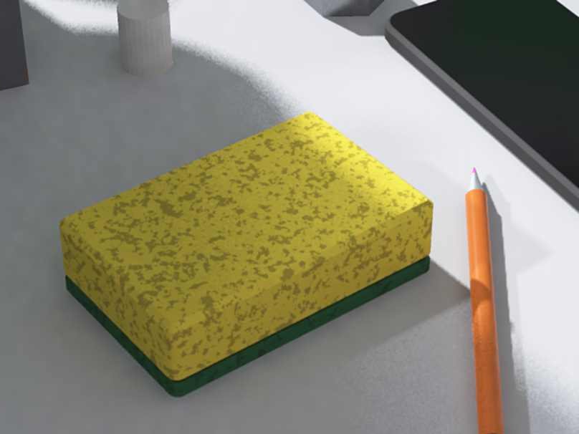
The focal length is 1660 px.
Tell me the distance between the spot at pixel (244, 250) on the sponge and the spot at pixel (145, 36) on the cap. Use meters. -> 0.145 meters.
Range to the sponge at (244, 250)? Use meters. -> 0.504 meters.
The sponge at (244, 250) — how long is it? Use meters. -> 0.106 meters.
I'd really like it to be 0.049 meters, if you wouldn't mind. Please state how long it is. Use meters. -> 0.106 meters.
